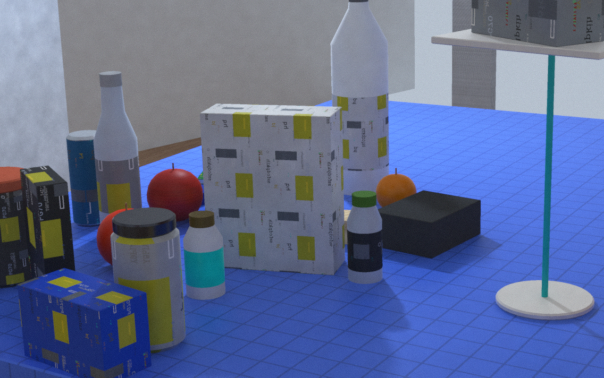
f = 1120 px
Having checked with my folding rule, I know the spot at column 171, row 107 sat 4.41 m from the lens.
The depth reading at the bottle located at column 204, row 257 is 1.01 m.
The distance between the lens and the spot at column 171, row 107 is 4.41 m.
